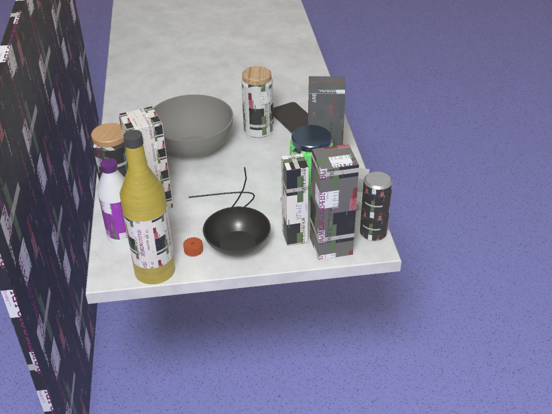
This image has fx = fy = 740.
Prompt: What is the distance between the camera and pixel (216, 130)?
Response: about 1.71 metres

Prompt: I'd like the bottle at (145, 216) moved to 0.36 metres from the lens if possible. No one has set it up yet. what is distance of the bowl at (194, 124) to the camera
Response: about 1.73 metres

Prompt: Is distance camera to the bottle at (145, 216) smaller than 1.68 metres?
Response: yep

